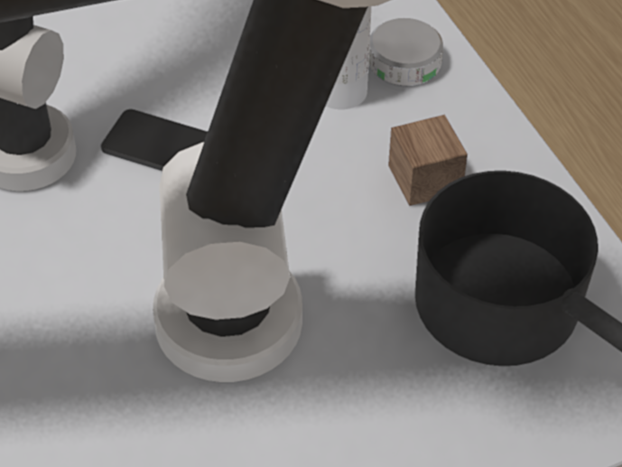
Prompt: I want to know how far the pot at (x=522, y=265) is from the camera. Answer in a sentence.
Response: Its depth is about 4.5 ft.

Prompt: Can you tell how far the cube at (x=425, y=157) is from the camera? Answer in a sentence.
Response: I'd estimate 4.5 ft.

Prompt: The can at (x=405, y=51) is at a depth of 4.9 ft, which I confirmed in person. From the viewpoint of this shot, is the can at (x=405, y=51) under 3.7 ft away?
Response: Nope

